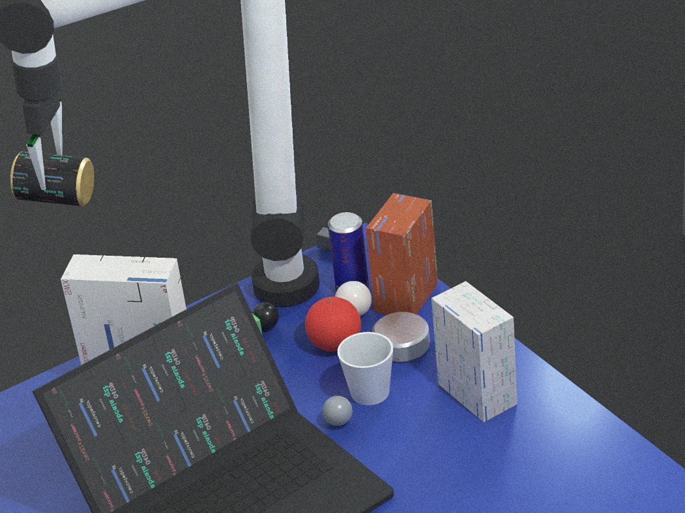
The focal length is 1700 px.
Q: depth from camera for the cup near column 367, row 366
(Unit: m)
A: 2.4
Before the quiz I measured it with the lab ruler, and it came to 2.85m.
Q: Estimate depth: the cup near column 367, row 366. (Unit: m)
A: 2.85
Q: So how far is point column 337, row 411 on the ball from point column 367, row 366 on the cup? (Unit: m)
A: 0.09
